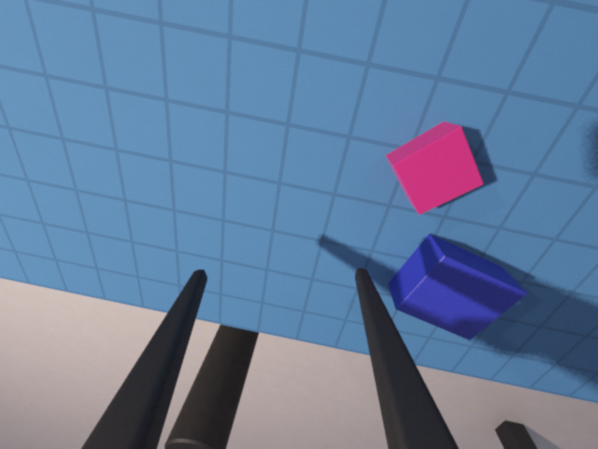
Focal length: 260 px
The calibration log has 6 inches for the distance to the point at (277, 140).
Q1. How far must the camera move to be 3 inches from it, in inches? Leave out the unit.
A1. 3

